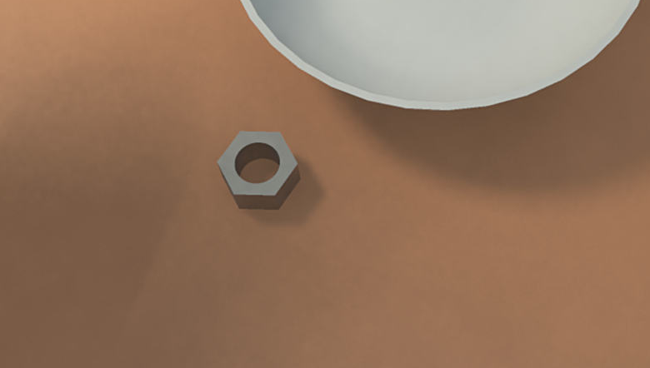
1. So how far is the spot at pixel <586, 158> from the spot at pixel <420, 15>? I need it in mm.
87 mm
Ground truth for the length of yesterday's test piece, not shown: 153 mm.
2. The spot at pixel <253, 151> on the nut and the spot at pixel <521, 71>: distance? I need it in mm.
104 mm
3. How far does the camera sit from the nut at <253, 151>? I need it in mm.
384 mm
